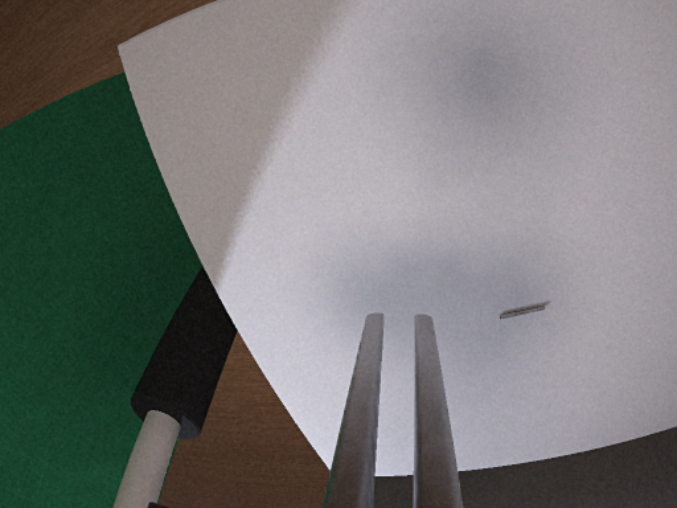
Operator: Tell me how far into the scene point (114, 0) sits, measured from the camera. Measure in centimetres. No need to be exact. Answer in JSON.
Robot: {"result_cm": 82}
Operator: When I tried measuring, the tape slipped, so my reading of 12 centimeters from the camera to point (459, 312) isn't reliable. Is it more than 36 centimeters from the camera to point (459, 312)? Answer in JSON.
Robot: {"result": false}
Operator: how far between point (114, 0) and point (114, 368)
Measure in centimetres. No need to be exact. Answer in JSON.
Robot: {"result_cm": 102}
